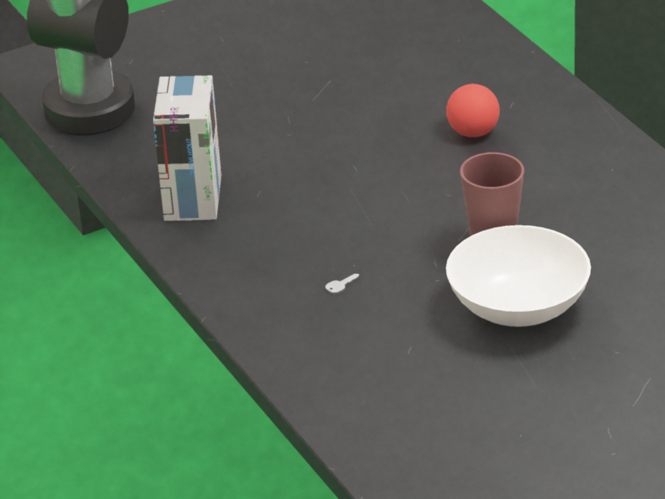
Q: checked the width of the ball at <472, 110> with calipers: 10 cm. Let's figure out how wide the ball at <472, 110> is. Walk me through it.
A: True span = 10.0 cm, as given
No estimate is needed, so the answer is 10.0 cm.
